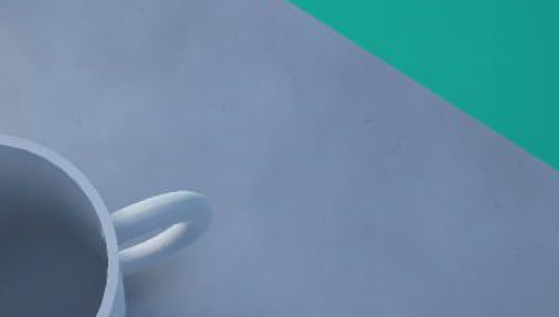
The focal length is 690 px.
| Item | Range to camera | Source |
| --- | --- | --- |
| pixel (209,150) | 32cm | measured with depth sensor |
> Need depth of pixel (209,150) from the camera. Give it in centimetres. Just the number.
32
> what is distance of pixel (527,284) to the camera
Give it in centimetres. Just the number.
32.9
